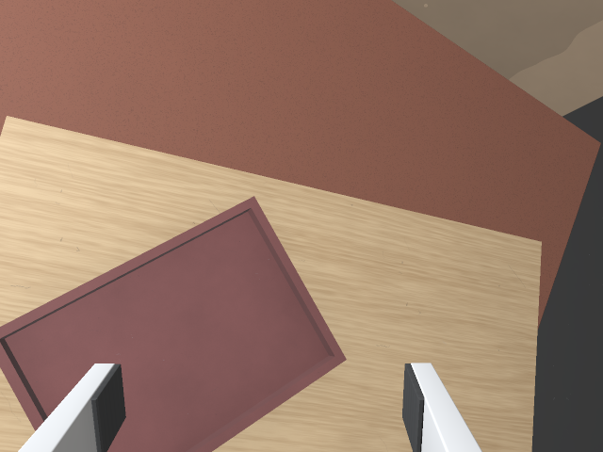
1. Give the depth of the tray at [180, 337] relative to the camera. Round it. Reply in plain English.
Somewhere near 43 centimetres.
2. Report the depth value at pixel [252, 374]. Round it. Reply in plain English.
Depth: 44 centimetres.
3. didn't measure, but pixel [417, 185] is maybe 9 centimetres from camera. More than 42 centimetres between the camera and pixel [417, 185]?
Yep
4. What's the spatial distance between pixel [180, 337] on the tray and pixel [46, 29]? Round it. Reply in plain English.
~29 centimetres
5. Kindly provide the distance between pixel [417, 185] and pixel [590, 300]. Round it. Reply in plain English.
Looks like 104 centimetres.
